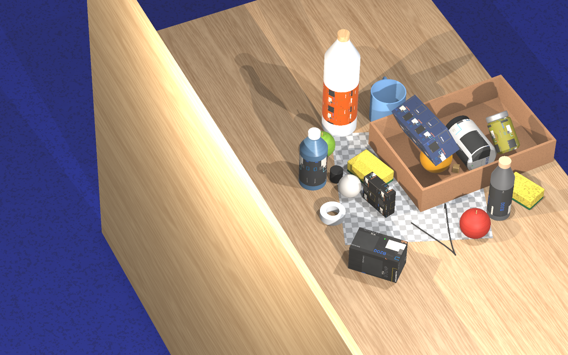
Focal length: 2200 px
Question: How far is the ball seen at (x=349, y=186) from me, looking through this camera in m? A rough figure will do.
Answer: 5.3

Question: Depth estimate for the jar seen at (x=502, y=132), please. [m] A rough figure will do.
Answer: 5.3

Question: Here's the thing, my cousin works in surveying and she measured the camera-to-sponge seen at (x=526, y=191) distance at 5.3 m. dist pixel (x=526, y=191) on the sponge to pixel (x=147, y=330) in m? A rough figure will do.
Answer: 1.2

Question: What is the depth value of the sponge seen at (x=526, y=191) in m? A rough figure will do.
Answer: 5.3

